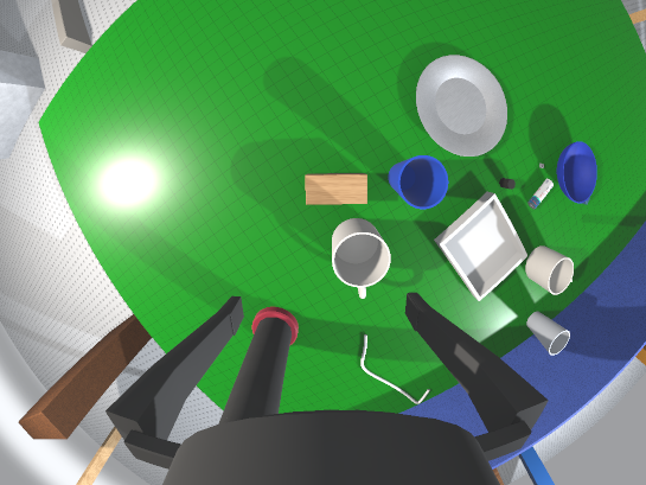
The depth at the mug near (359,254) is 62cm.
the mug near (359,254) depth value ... 62cm
